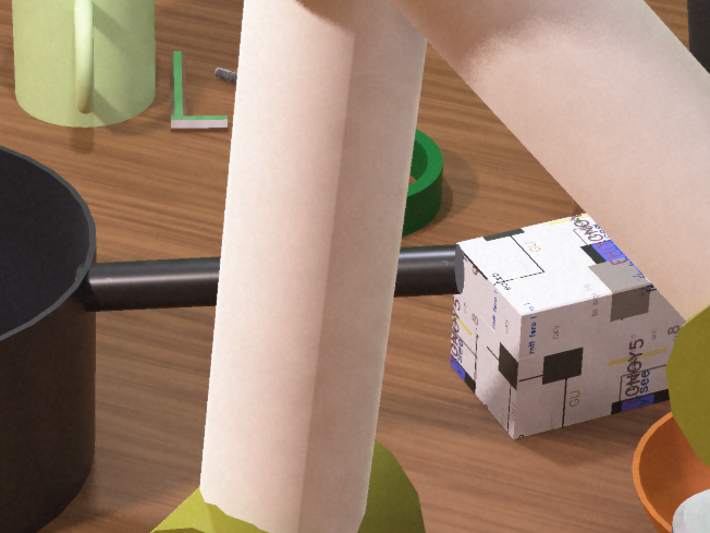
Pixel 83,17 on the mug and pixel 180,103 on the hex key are 9 cm apart.
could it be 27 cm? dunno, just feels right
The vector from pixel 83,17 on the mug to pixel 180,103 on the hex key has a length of 9 cm.
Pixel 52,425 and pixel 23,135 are 35 cm apart.
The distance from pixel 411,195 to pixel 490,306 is 16 cm.
